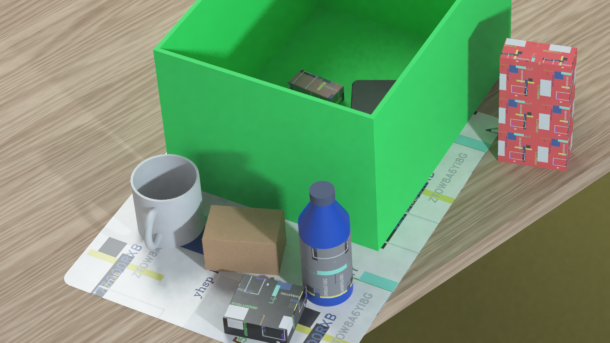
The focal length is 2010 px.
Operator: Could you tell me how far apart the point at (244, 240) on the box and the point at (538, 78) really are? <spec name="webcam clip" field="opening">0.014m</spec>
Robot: 0.41m
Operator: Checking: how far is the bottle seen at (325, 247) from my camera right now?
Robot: 2.35m
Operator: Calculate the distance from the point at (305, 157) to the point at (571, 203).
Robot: 1.36m
